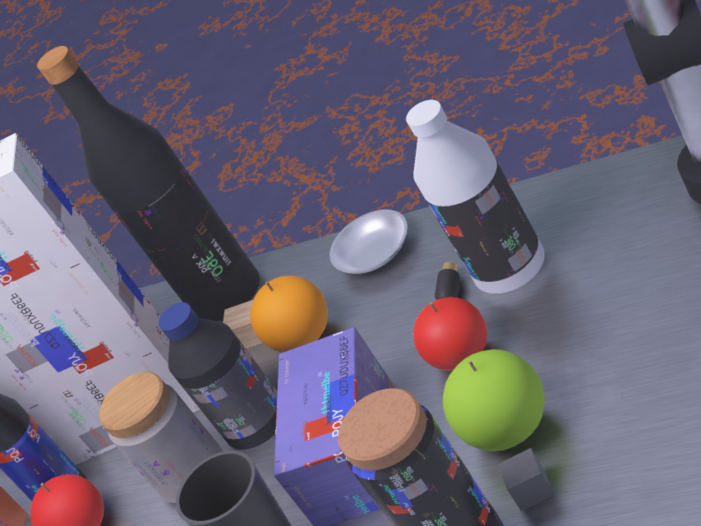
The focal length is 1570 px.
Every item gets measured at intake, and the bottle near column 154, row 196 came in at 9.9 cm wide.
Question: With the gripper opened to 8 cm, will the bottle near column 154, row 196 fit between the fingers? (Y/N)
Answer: N

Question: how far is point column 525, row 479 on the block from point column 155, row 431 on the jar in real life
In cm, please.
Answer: about 42.5 cm

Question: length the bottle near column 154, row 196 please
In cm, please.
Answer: about 39.9 cm

